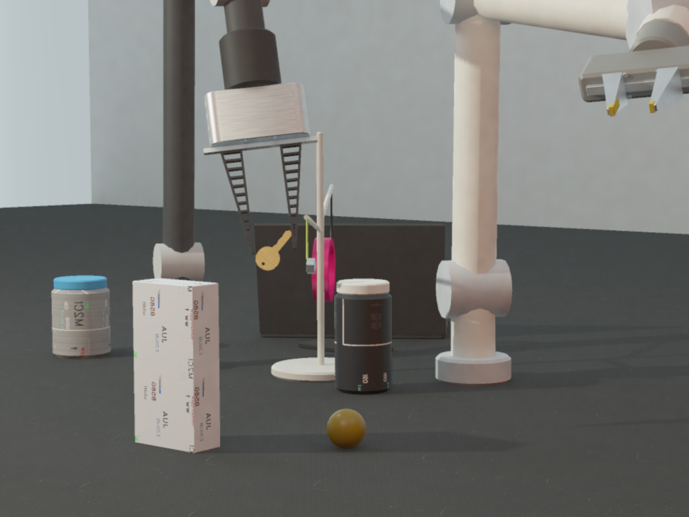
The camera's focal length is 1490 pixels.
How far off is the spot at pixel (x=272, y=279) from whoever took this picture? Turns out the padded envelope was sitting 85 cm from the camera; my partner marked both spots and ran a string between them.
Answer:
245 cm
